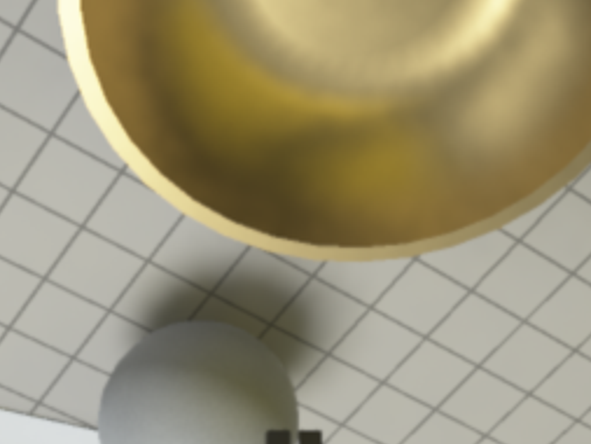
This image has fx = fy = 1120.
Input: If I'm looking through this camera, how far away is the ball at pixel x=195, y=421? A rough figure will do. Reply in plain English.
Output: Close to 0.2 m.
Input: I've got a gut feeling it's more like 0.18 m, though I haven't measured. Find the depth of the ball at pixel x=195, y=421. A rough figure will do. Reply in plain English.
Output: Close to 0.2 m.
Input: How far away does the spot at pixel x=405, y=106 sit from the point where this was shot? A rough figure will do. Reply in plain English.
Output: The camera is 0.2 m from the spot at pixel x=405, y=106.
